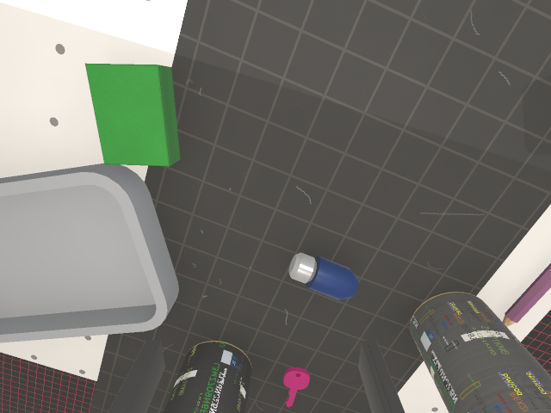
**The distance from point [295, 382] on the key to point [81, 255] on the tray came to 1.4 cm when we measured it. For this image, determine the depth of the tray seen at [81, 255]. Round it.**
20 cm

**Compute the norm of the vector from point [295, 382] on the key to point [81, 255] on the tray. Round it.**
Roughly 19 cm. The 1.4 cm figure must have the wrong number or unit.

